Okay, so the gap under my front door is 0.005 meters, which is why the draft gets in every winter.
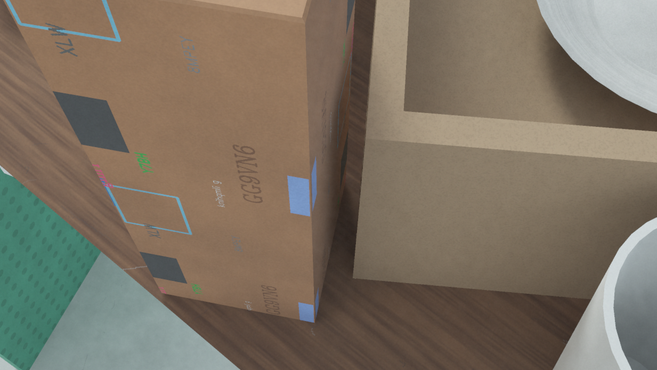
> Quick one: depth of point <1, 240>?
1.031 meters
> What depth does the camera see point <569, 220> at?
0.274 meters
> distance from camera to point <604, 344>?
0.22 meters
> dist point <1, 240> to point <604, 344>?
0.965 meters
